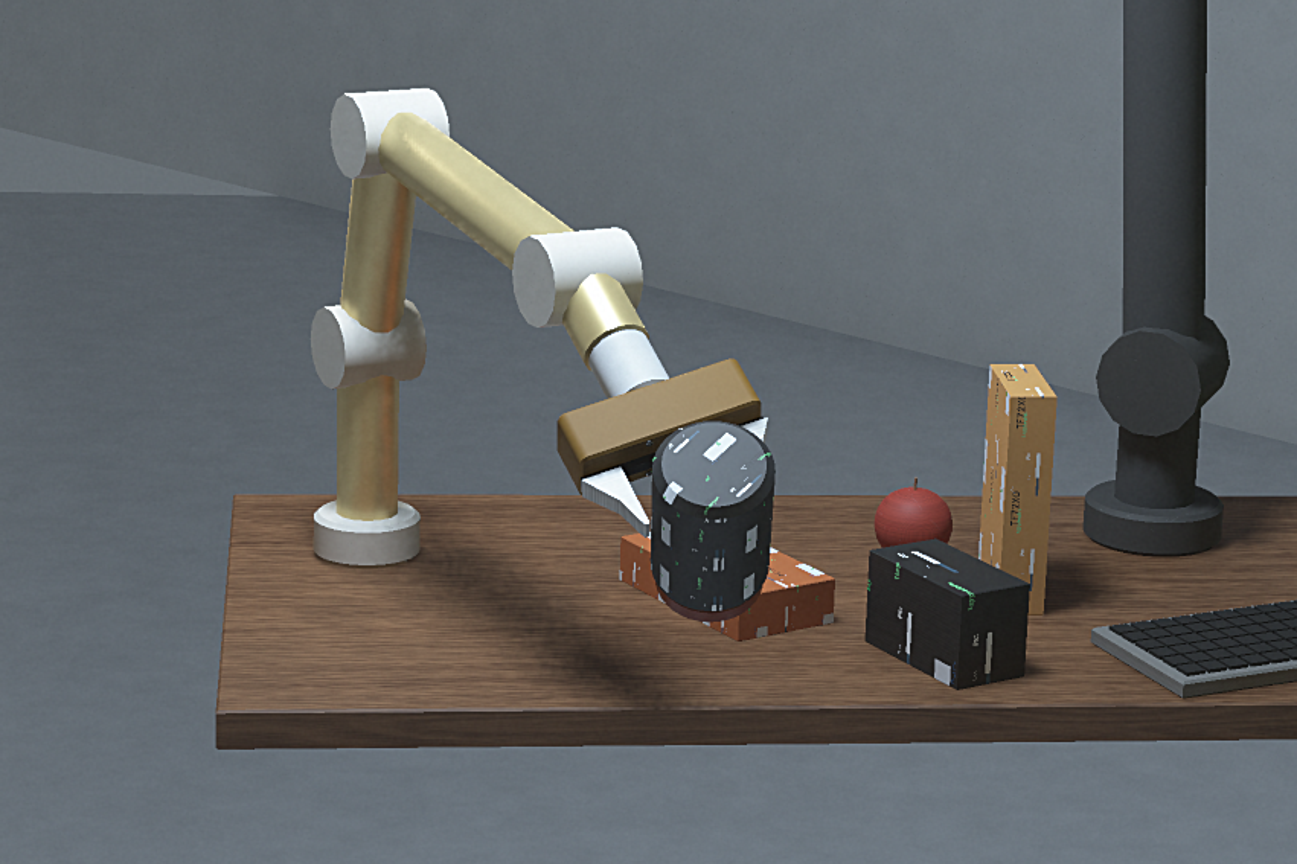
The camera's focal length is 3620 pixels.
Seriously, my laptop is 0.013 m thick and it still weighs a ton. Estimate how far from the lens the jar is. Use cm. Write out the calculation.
Actual size ≈ 7.9 cm
Endpoints: (650, 518), (771, 523)
Size in the image = √((771 - 650)² + (523 - 518)²) = 121 px
Distance from the camera = focal length × actual size / size in the image = 3620 × 7.9 / 121 = 236.3 cm
